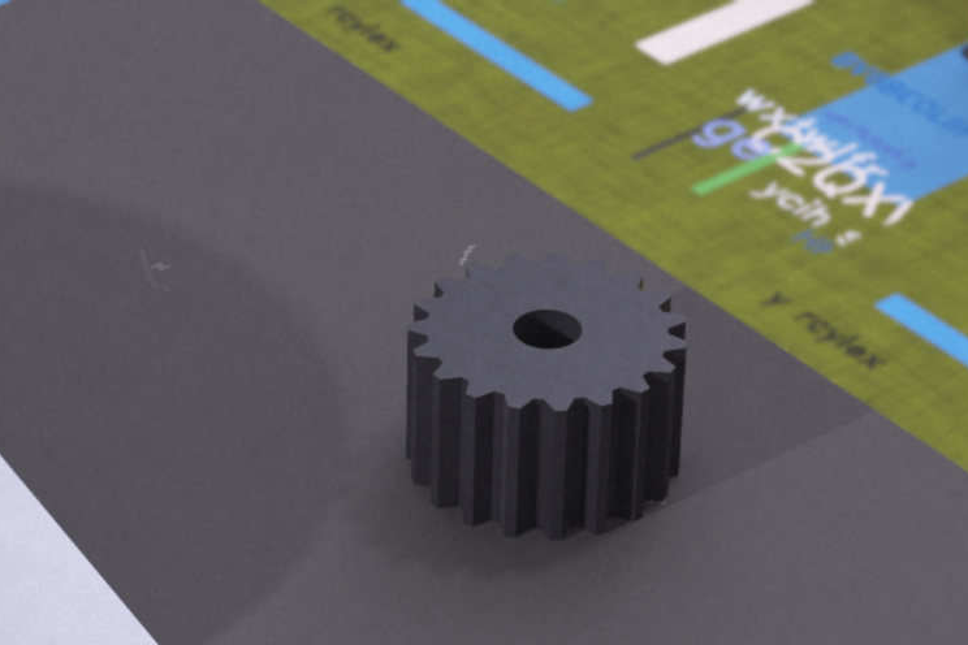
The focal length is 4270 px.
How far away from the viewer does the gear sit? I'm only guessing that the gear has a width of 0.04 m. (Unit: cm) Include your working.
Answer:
Actual span ≈ 4.1 cm
Endpoints: (408, 394), (683, 398)
Apparent span = √((683 - 408)² + (398 - 394)²) = 275 px
Distance from the camera = focal length · actual span / apparent span = 4270 · 4.1 / 275 = 63.7 cm
